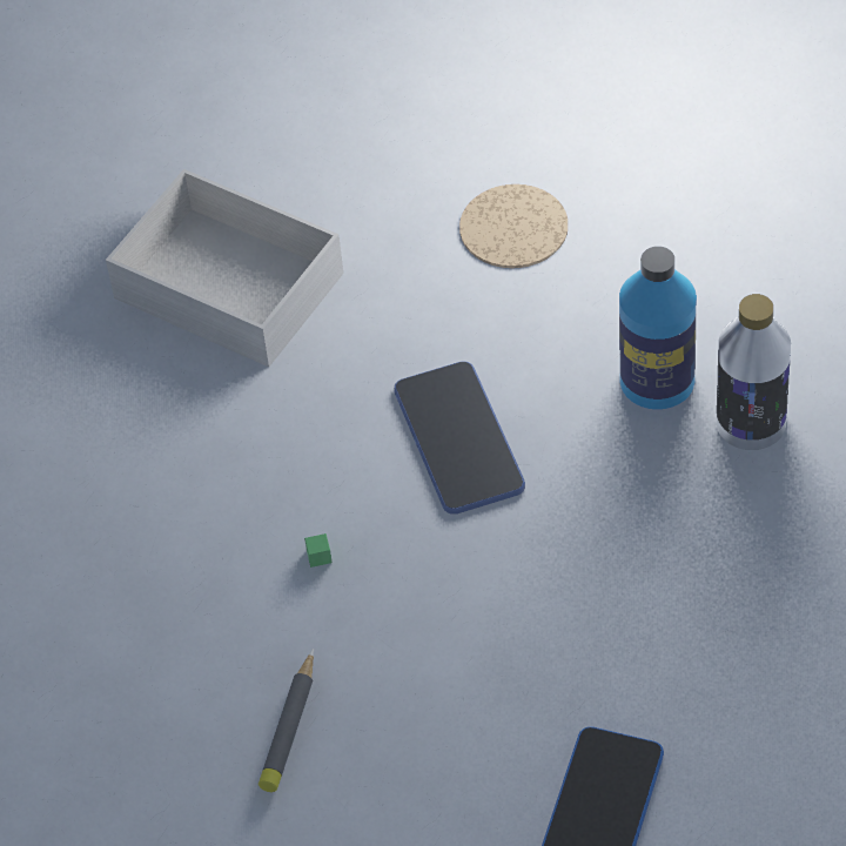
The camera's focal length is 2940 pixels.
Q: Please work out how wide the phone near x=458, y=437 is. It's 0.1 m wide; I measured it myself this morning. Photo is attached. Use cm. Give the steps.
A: Real size = 10.0 cm (your figure)
There's nothing to calculate: the width is 10.0 cm.
